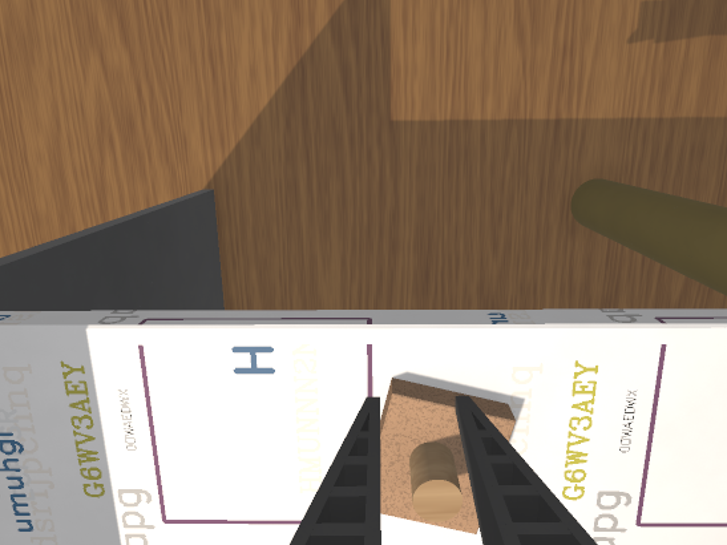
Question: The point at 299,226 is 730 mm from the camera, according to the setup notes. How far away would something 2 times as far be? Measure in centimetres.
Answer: 146 centimeters.

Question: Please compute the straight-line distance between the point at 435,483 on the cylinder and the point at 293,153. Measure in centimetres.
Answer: 56.6 centimeters.

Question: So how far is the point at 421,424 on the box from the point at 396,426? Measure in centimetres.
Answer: 1.1 centimeters.

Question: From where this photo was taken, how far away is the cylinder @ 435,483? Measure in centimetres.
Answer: 20.8 centimeters.

